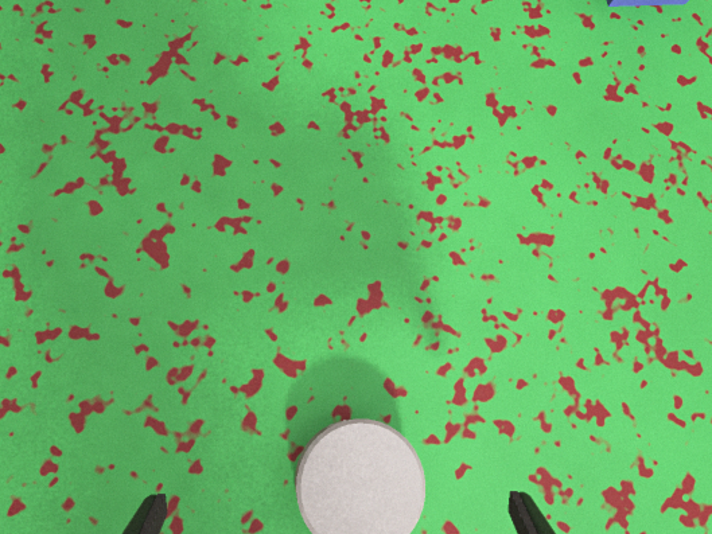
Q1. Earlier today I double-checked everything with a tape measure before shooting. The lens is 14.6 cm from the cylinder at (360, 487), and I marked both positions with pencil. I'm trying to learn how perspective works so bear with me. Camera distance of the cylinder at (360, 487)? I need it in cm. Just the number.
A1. 14.6

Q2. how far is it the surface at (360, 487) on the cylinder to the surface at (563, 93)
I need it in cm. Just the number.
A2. 15.4

